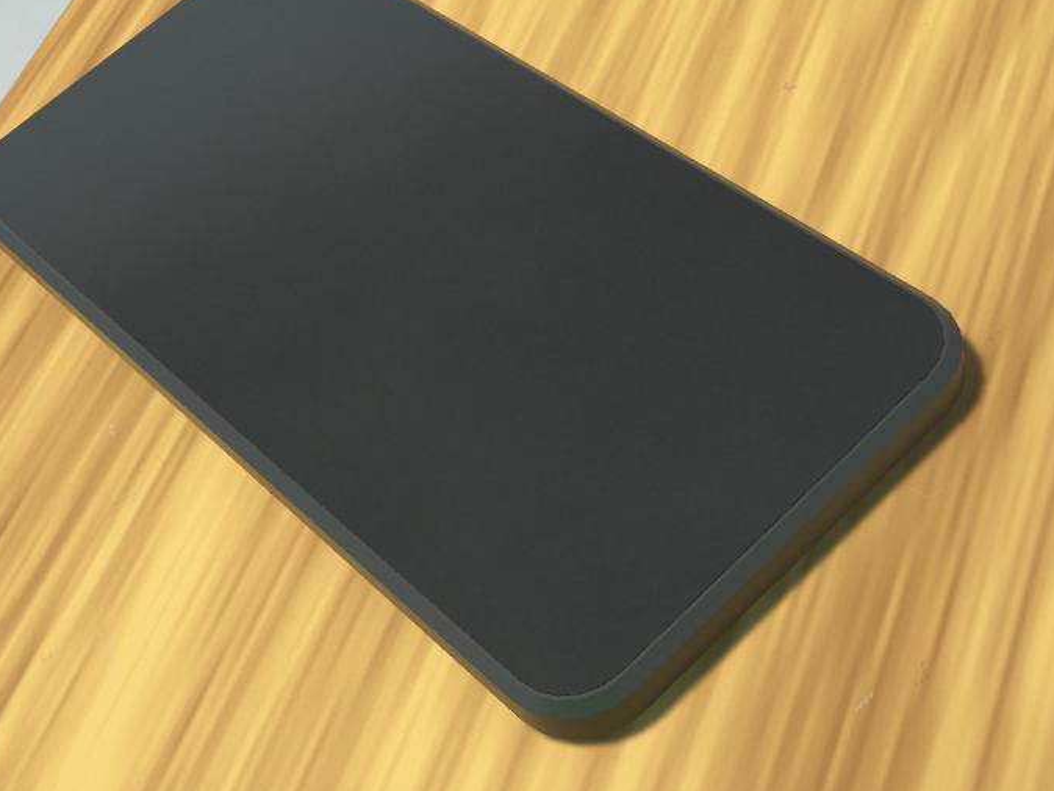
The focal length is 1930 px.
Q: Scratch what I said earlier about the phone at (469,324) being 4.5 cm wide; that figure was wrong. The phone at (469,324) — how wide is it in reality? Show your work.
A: Distance from the camera ≈ 25.5 cm
Edges: (274, 494), (616, 116)
Apparent size = √((616 − 274)² + (494 − 116)²) = 510 px
Real size = distance from the camera × apparent size ÷ focal length = 25.5 × 510 ÷ 1930 = 6.7 cm
